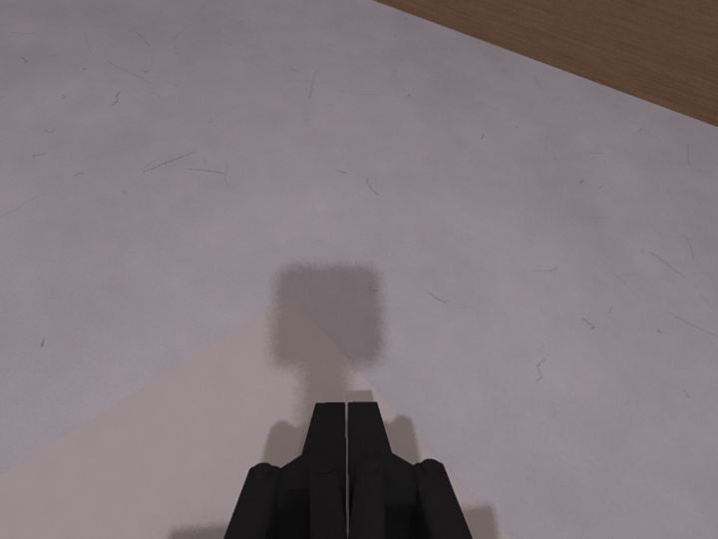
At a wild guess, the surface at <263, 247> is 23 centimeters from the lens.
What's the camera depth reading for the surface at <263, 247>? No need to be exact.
~21 centimeters
